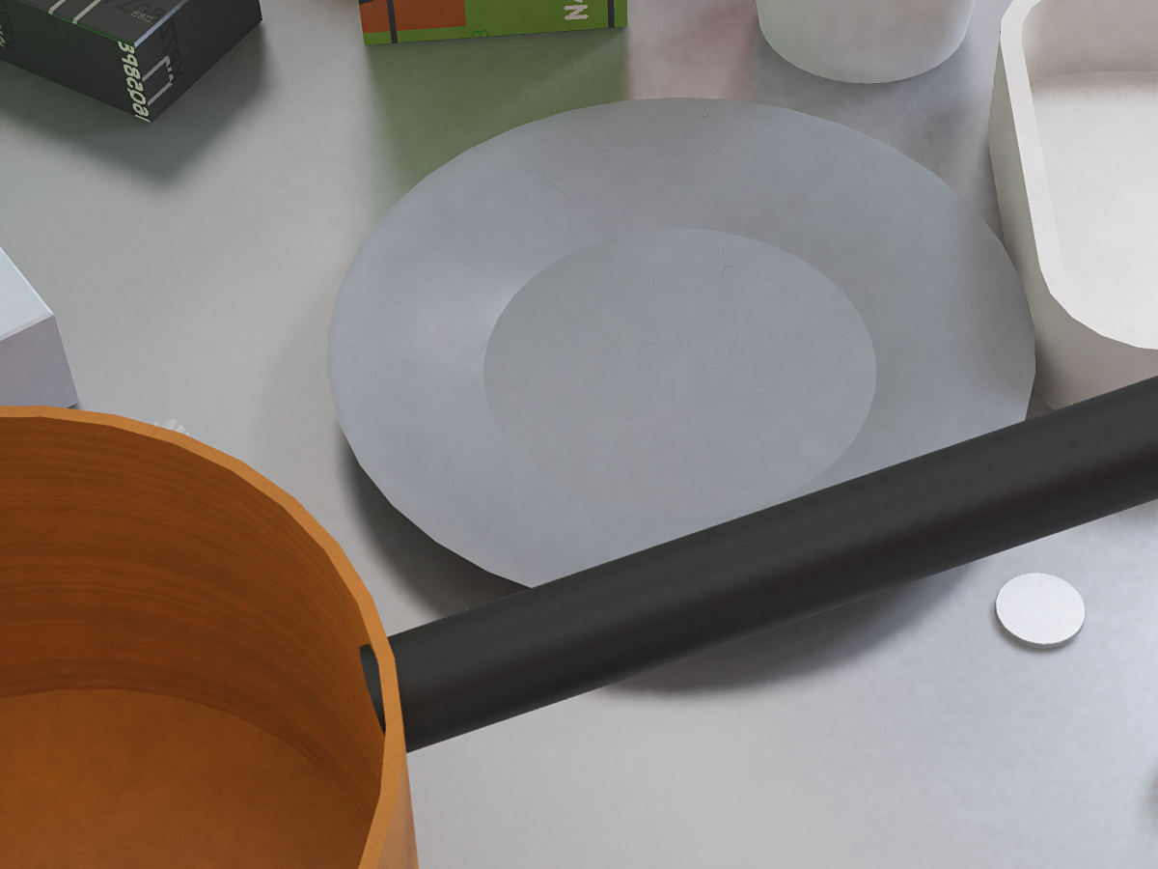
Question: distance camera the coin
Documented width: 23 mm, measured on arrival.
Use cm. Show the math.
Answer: Physical size ≈ 2.3 cm (given)
Edge pixels: (995, 610), (1085, 610)
Size in pixels = 1085 - 995 = 90 px
Focal length ≈ 2340 px
Distance from the camera = focal length · physical size / size in pixels = 2340 · 2.3 / 90 = 59.8 cm
